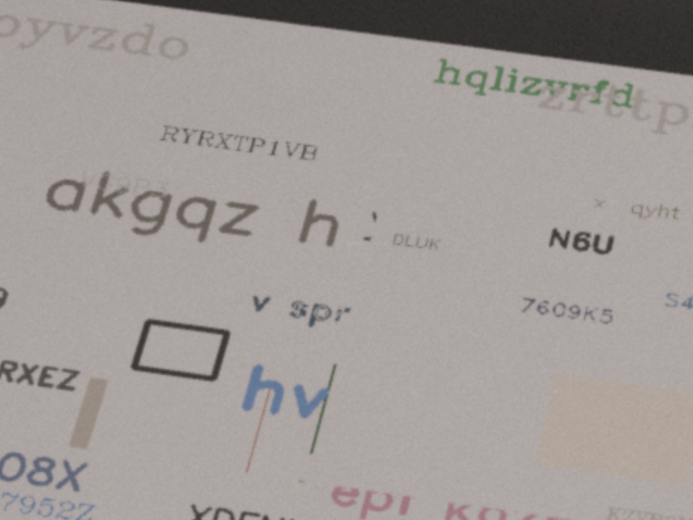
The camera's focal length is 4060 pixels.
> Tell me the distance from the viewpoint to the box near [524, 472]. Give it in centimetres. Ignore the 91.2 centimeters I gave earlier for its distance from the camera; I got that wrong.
48.6 centimeters
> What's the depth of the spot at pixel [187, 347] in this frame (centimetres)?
50.1 centimeters
